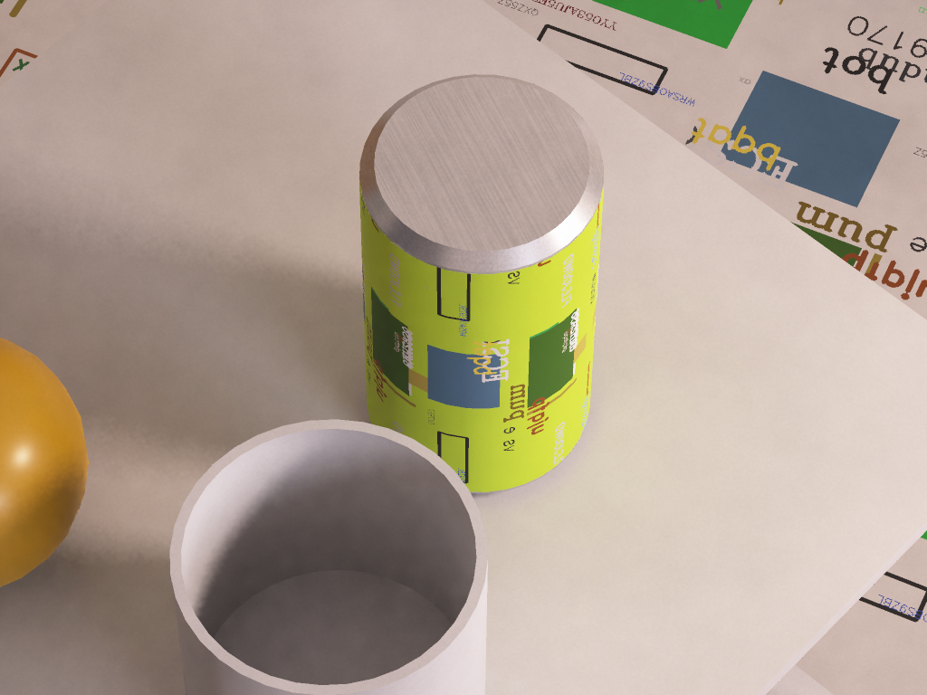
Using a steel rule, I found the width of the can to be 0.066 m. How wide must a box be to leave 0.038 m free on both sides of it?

0.142 m

